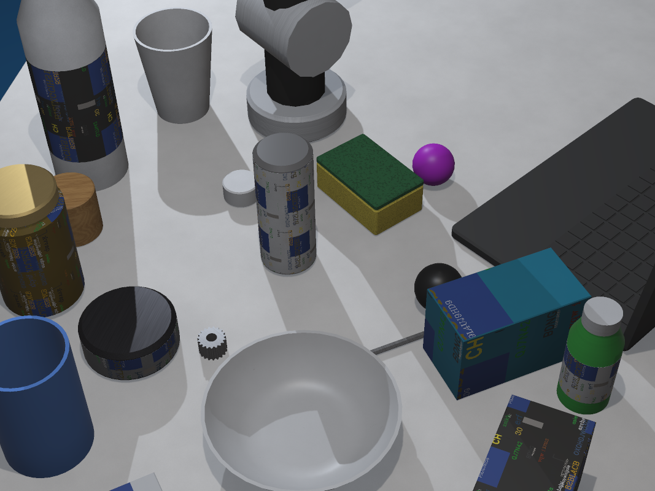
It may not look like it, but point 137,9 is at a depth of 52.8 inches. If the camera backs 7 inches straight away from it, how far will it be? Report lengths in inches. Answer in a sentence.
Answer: That would be 59.8 inches.
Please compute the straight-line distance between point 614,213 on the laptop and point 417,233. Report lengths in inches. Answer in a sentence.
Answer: Point 614,213 on the laptop and point 417,233 are 7.6 inches apart.
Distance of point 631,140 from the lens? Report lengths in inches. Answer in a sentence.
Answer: Point 631,140 has a depth from the camera of 44.3 inches.
